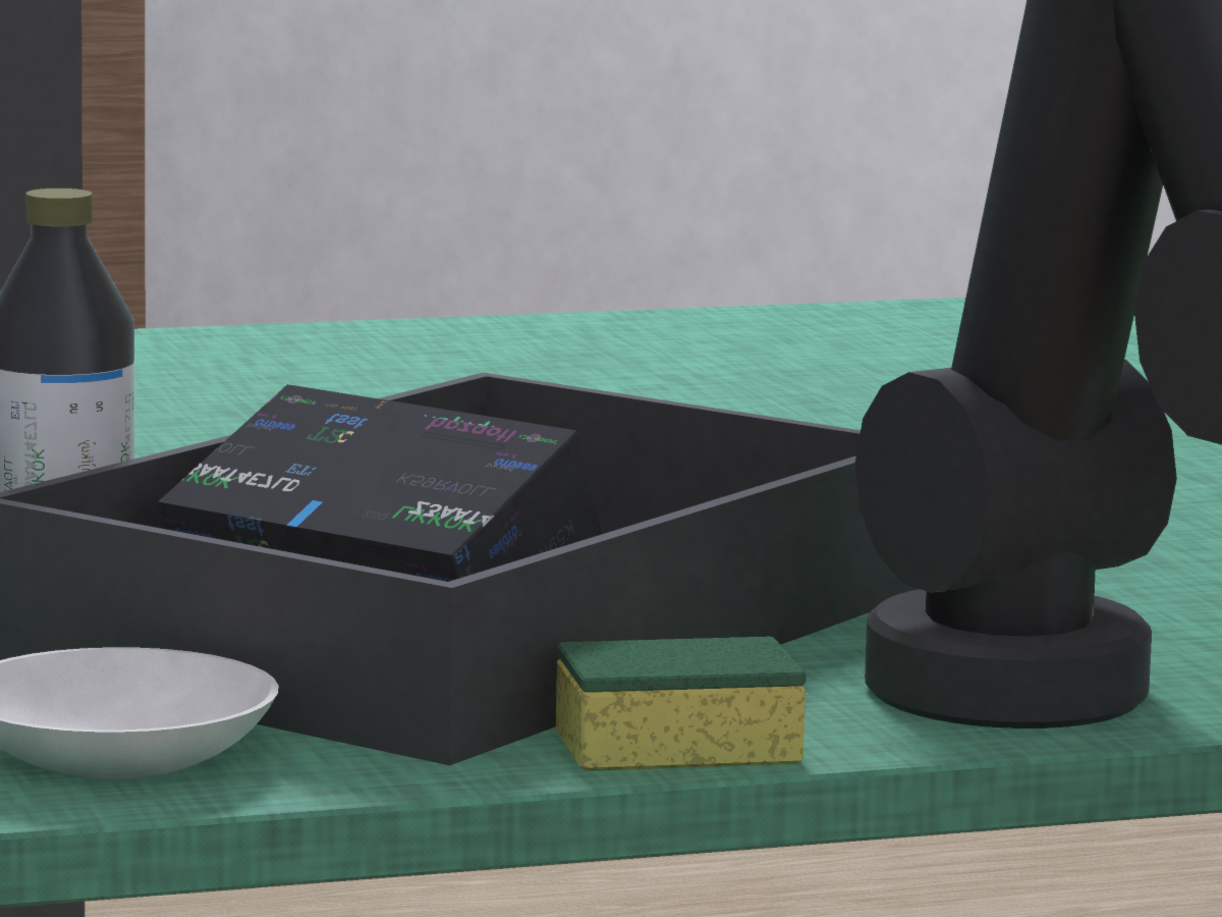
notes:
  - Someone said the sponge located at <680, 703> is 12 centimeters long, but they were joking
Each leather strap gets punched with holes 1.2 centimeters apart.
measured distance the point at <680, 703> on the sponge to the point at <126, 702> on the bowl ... 24 centimeters
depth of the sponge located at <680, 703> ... 184 centimeters
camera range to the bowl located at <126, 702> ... 189 centimeters
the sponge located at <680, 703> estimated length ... 10 centimeters
